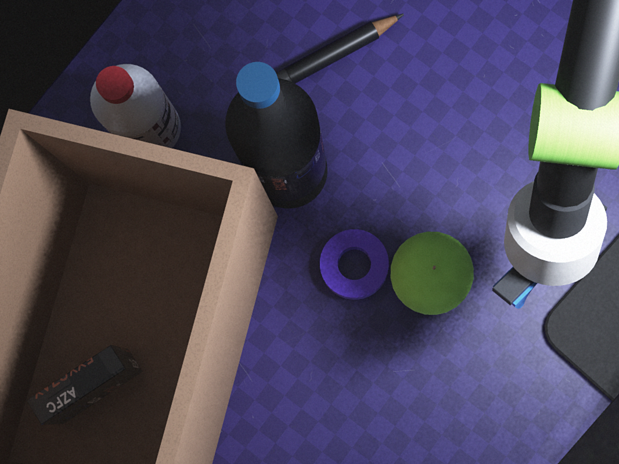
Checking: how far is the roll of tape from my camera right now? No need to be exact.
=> Somewhere near 107 cm.
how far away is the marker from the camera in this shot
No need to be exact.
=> It's about 110 cm away.
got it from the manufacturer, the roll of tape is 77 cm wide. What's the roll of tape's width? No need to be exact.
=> I think there's been a mix-up: it looks like 6 cm, not 77 cm.
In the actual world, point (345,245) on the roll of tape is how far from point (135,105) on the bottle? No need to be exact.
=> Just about 24 cm.
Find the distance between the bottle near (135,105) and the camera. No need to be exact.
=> The depth is 98 cm.
